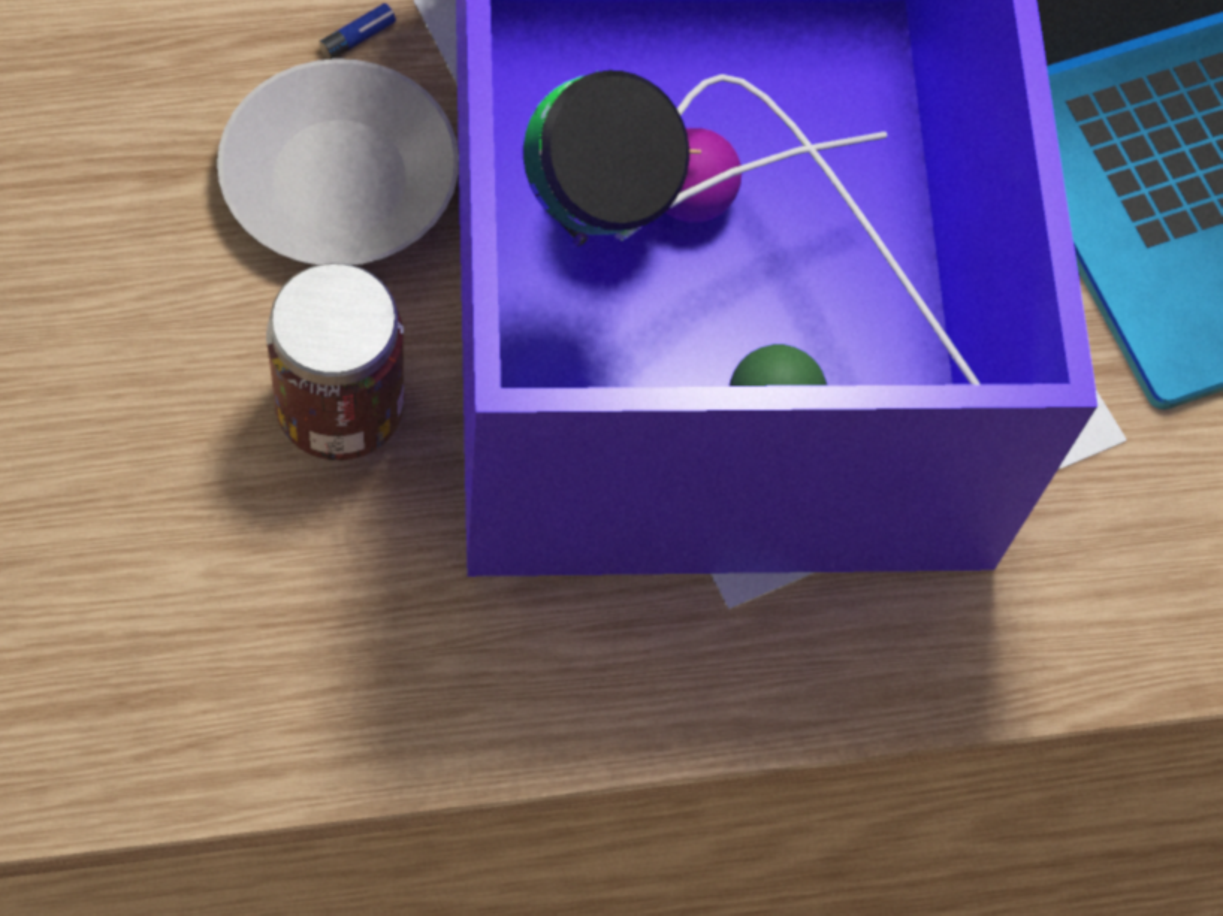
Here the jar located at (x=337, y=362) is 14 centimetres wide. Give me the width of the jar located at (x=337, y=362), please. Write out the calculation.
True span = 14.0 cm (as stated)
Answer: 14.0 cm
